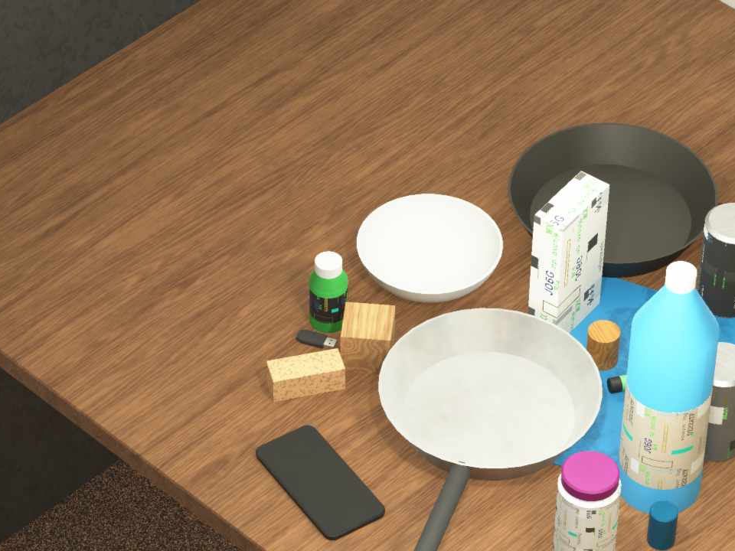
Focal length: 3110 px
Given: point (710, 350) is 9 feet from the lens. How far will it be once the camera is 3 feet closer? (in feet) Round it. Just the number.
6
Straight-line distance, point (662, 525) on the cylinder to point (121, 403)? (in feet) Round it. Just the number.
2
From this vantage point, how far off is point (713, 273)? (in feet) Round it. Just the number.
10
